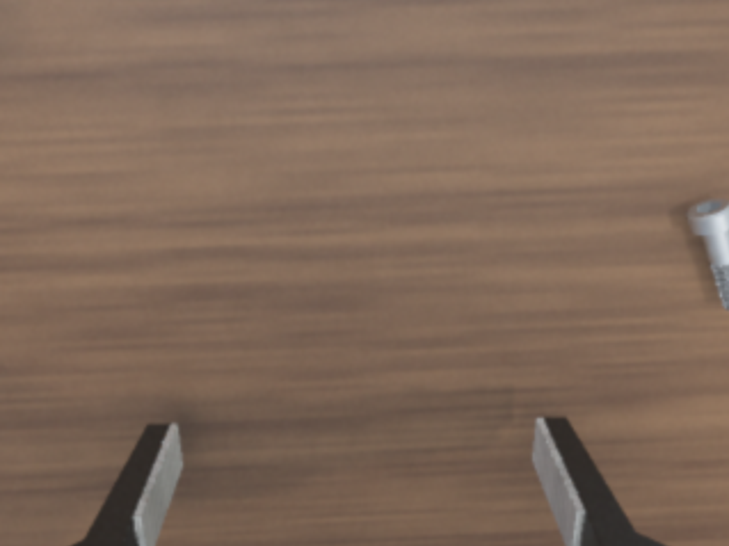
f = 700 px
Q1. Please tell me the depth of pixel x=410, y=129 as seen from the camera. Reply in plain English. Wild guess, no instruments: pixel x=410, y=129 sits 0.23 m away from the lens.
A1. Along the camera's viewing axis, pixel x=410, y=129 is 0.15 m out.

